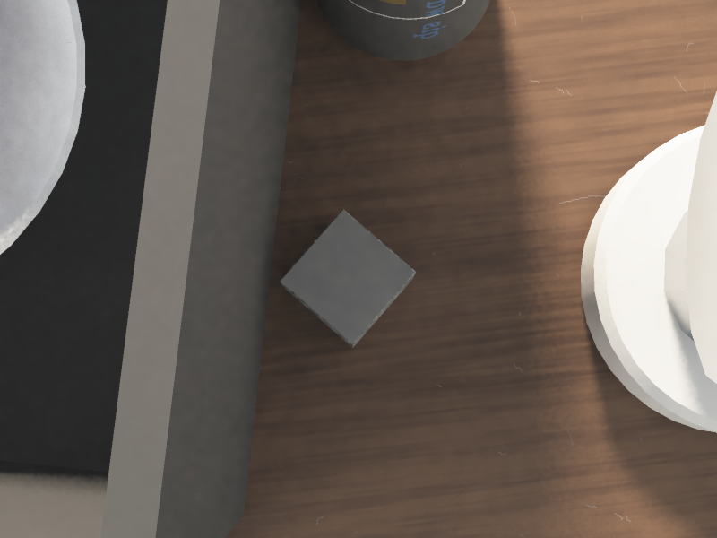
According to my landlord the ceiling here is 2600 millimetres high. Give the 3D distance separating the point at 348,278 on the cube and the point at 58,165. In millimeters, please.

120 millimetres.

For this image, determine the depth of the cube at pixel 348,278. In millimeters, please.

442 millimetres.

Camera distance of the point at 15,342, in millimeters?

475 millimetres.

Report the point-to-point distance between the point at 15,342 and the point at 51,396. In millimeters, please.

28 millimetres.

